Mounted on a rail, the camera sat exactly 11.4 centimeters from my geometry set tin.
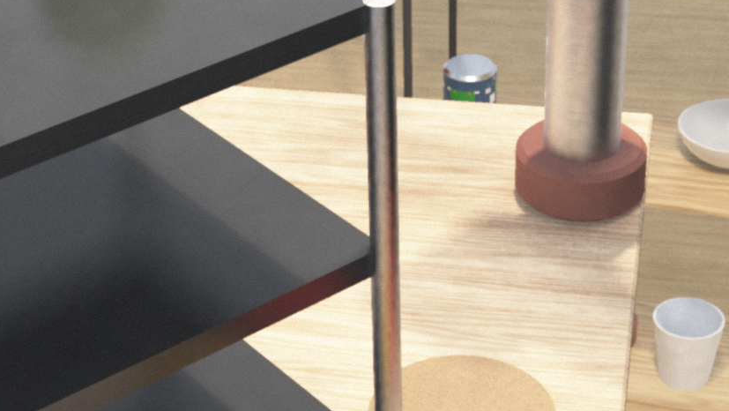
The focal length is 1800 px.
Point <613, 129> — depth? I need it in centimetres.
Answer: 112.3
